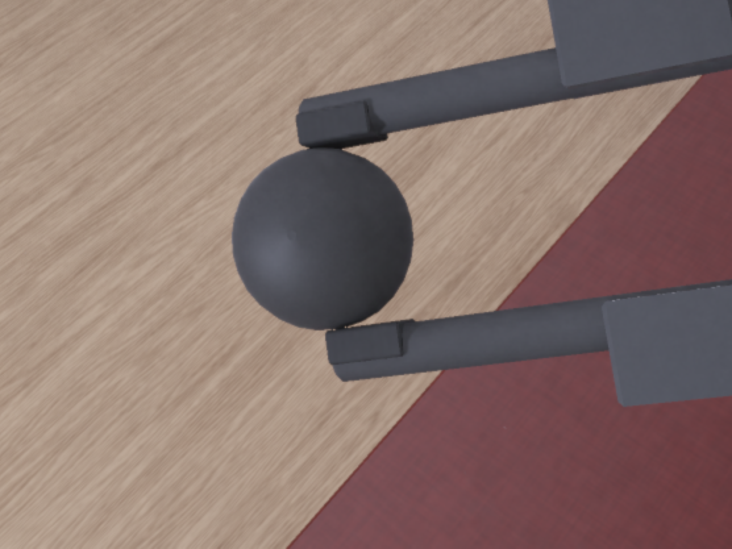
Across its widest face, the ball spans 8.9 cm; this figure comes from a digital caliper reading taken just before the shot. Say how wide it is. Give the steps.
Actual span = 8.9 cm (as stated)
So the width is 8.9 cm.
